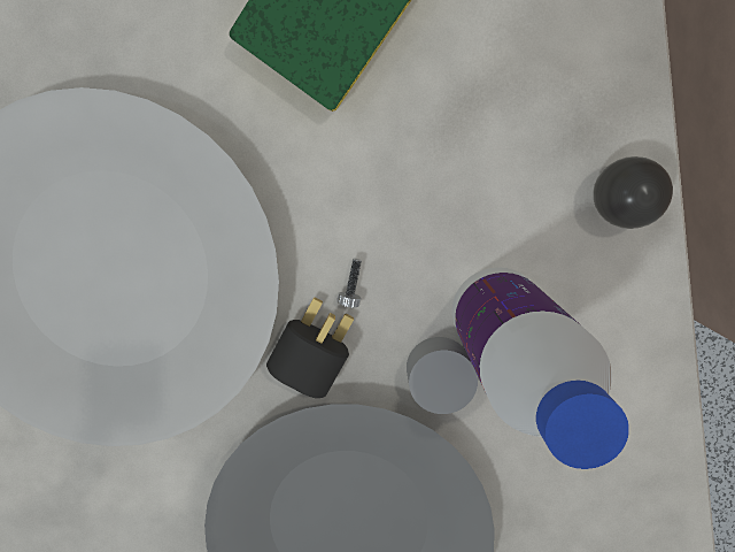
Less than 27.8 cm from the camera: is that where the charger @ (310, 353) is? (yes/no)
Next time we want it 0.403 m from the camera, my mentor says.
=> no
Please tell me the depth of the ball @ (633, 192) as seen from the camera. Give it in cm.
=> roughly 34.1 cm
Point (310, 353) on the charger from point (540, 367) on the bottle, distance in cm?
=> roughly 14.9 cm
